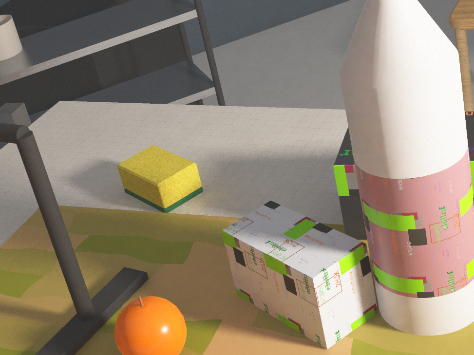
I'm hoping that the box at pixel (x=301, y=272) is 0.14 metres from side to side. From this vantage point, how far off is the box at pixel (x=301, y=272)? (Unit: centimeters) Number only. 76.8
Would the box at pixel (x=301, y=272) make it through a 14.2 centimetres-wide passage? Yes.
